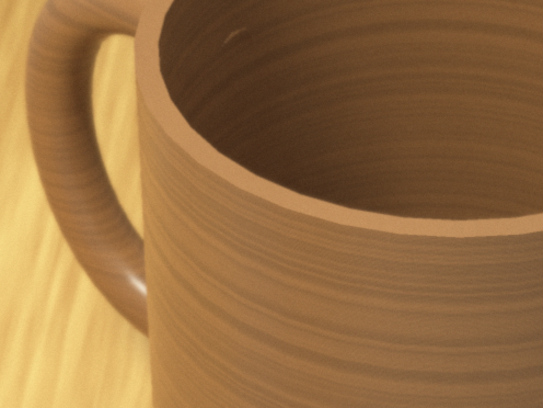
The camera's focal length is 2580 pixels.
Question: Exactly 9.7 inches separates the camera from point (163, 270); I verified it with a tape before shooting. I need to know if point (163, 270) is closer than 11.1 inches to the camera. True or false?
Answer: true

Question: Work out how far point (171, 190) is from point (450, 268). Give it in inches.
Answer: approx. 1.1 inches

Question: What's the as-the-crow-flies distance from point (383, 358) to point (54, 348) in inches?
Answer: approx. 3.8 inches

